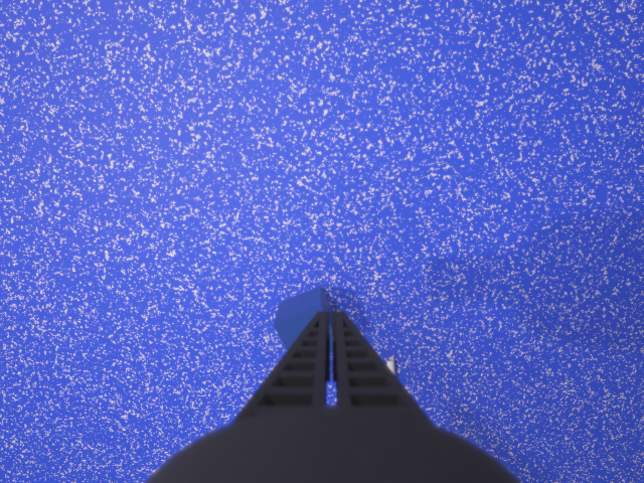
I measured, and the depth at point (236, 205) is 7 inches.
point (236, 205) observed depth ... 7 inches
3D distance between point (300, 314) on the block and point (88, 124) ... 6 inches
